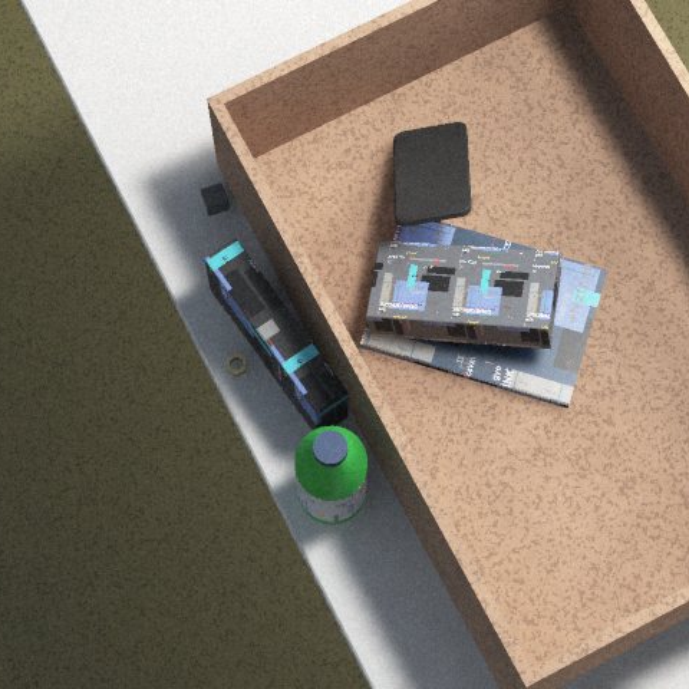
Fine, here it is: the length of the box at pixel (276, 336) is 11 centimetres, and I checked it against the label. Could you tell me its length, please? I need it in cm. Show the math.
Physical size = 11.0 cm (as stated)
So the length is 11.0 cm.
